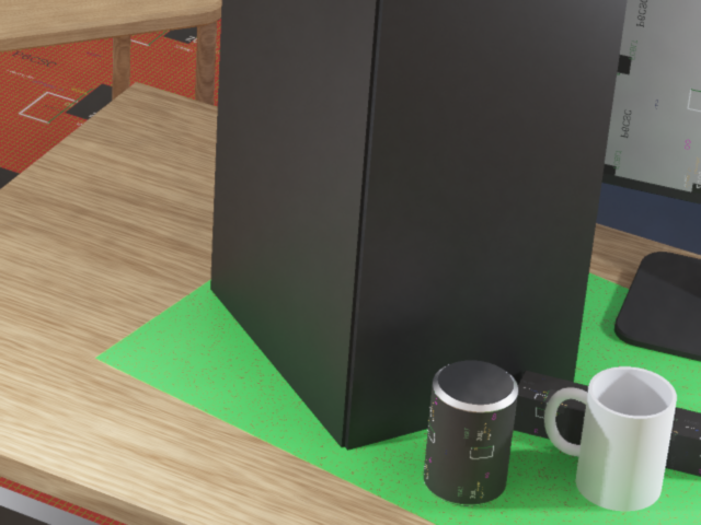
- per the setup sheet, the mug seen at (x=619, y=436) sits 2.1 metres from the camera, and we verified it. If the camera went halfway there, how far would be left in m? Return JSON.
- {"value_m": 1.05}
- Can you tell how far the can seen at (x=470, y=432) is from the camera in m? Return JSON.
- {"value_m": 2.09}
